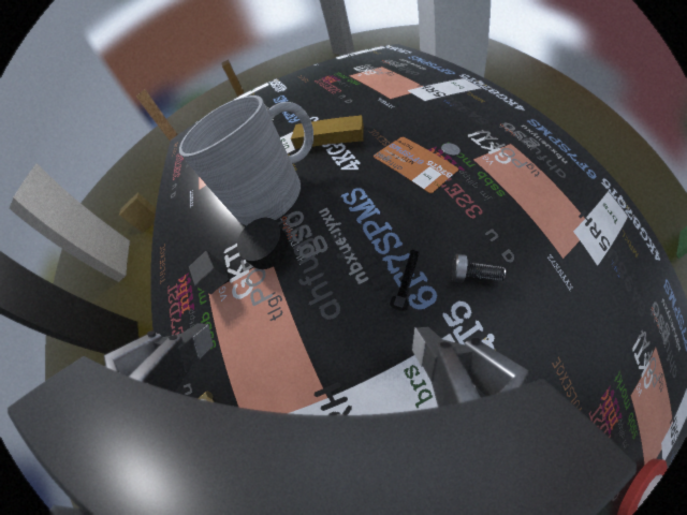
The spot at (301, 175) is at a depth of 10.7 inches.
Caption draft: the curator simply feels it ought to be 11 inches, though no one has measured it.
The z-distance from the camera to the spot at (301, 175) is 10.7 inches.
